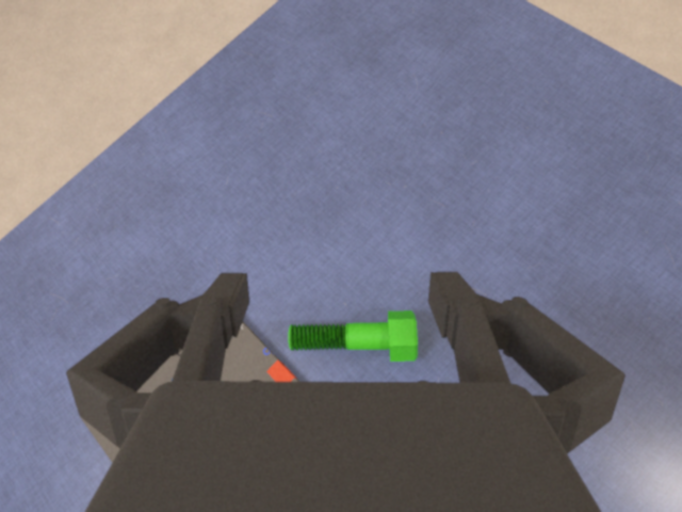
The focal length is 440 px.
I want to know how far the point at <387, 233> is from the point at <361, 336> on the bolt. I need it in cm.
9.3cm.

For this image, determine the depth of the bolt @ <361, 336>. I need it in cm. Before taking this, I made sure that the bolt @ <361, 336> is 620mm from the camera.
62cm.

